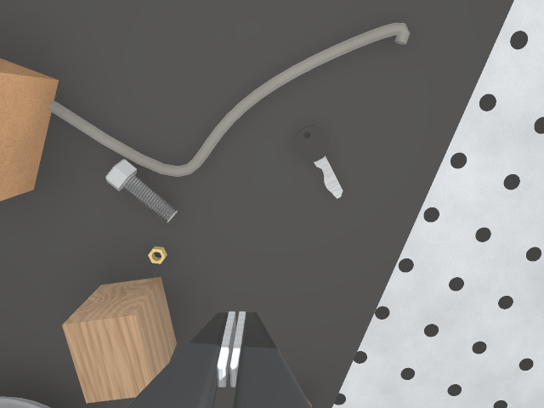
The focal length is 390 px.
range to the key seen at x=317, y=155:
234 millimeters.
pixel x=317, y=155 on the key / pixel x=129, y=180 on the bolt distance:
112 millimeters.
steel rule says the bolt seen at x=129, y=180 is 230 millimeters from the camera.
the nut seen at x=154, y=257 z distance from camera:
251 millimeters.
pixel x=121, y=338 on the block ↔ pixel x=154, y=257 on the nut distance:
55 millimeters.
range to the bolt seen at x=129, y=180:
230 millimeters.
